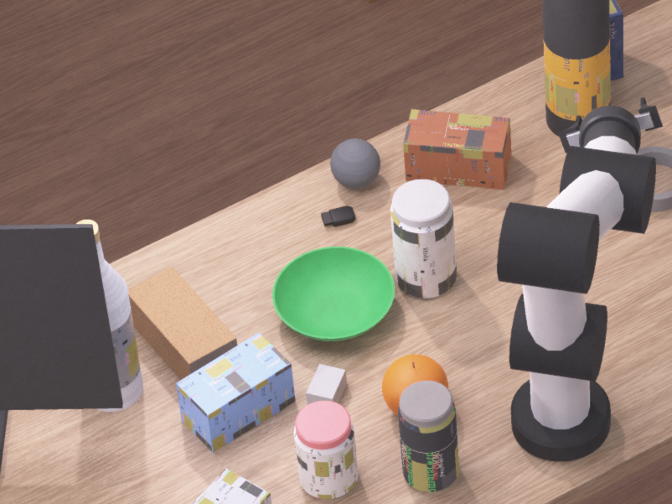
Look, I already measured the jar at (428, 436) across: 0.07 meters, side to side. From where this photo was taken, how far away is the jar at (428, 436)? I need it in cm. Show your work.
Actual size = 7.0 cm (as stated)
Edge pixels: (399, 438), (456, 434)
Size in pixels = √((456 − 399)² + (438 − 434)²) = 57 px
Focal length ≈ 3530 px
Depth = focal length × actual size ÷ size in pixels = 3530 × 7.0 ÷ 57 = 433.5 cm
